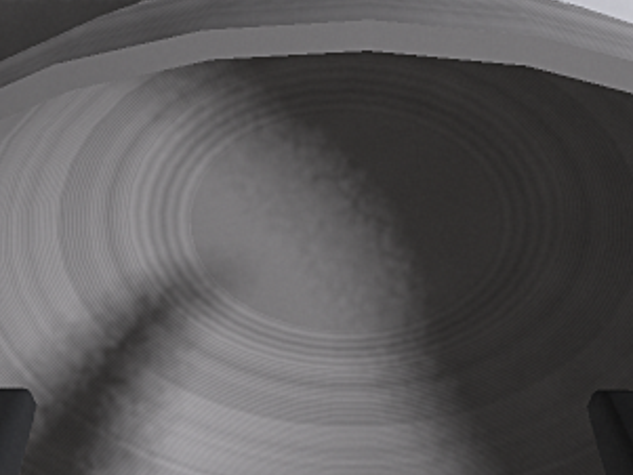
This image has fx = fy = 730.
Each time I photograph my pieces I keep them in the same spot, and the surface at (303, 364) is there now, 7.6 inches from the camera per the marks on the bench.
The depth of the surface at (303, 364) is 7.6 inches.
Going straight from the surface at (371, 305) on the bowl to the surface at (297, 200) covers 1.5 inches.
